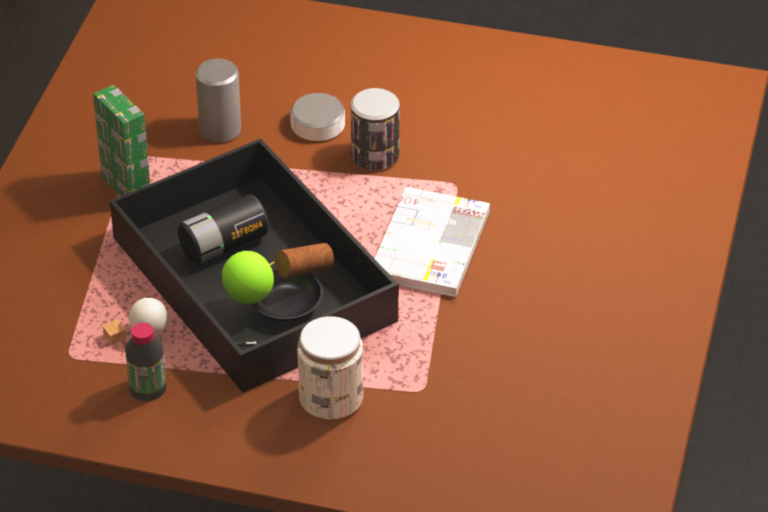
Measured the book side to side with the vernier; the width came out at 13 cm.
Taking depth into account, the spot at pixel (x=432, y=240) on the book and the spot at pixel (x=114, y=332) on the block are 48 cm apart.
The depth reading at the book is 342 cm.
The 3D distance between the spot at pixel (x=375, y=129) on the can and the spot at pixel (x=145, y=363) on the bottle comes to 56 cm.
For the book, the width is 13 cm.
